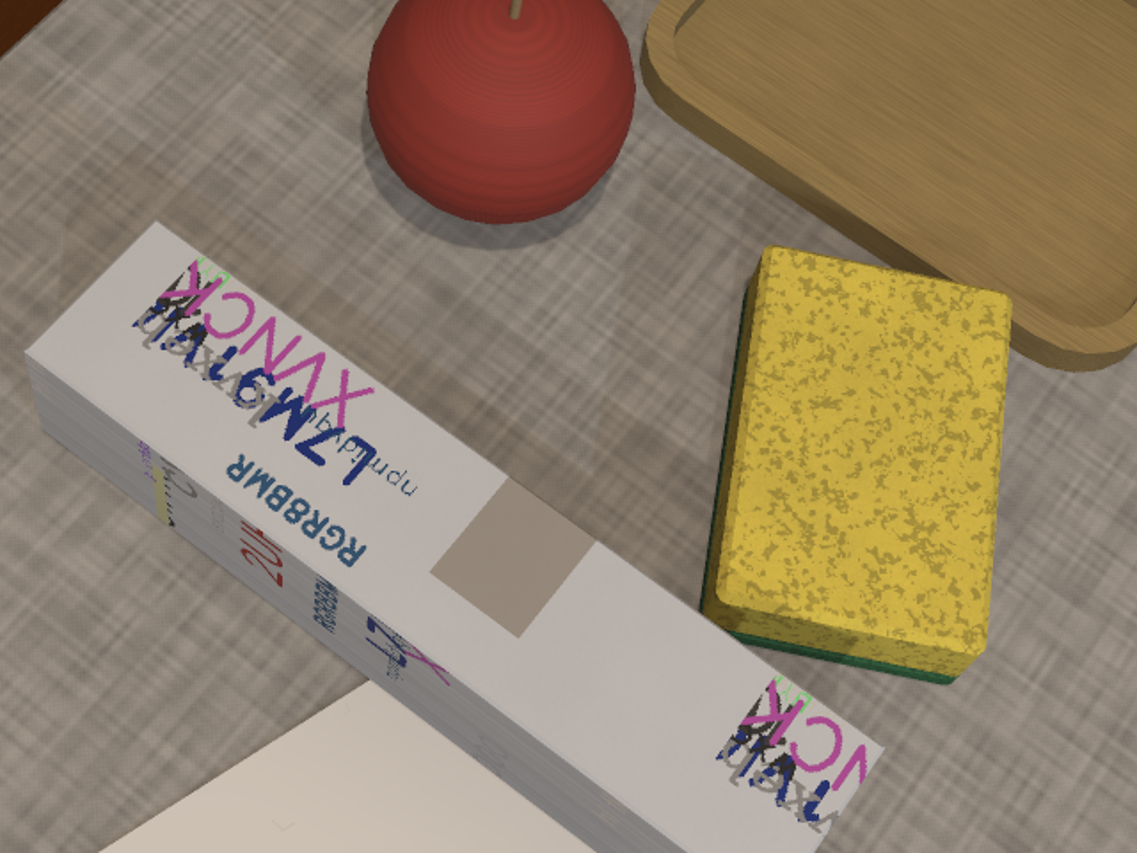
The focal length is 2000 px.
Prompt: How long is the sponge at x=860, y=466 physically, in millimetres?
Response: Probably 100 mm.

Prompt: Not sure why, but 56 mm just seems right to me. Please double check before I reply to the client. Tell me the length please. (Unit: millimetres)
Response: 100 mm end to end.

